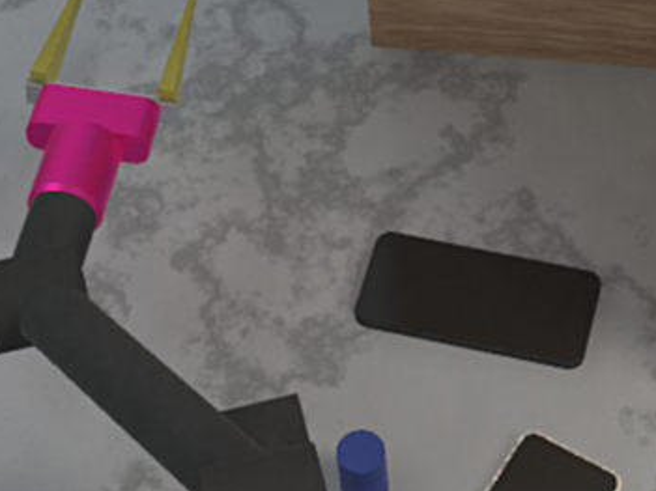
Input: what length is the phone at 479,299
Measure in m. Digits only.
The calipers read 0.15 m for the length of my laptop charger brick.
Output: 0.16
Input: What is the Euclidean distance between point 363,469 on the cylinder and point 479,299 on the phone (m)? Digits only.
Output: 0.17
